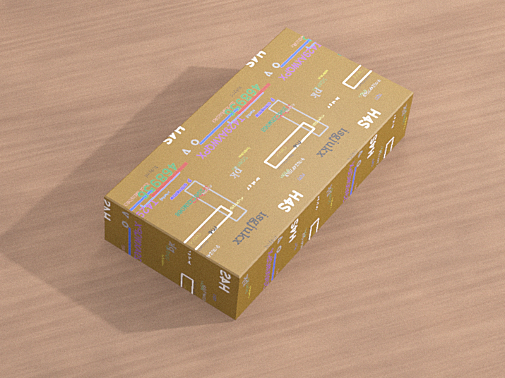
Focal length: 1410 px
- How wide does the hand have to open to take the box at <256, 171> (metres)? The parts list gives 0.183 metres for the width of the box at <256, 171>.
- 0.183 metres
